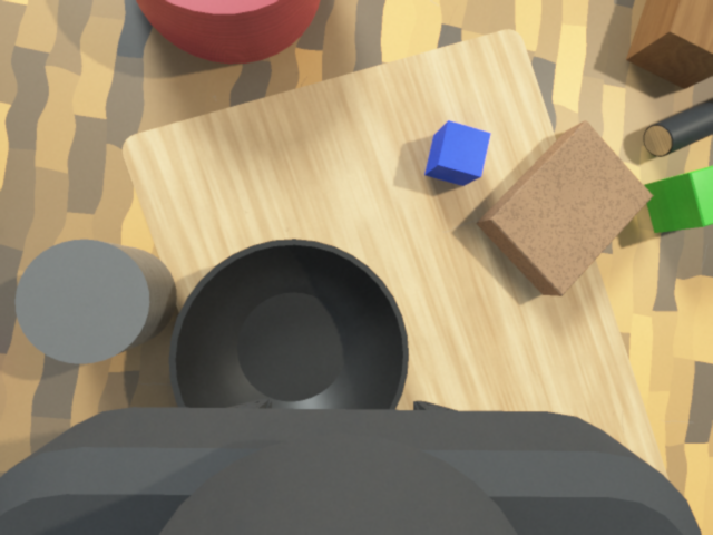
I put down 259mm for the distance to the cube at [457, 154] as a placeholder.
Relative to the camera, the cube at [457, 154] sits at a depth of 243mm.
